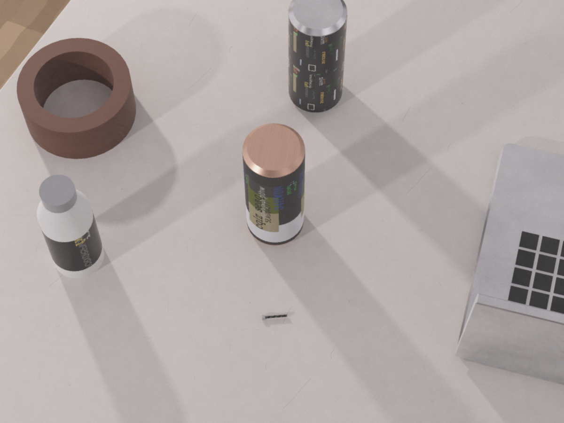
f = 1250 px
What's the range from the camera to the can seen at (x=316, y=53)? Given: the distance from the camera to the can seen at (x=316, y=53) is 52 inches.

52 inches

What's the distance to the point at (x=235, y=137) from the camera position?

55.6 inches

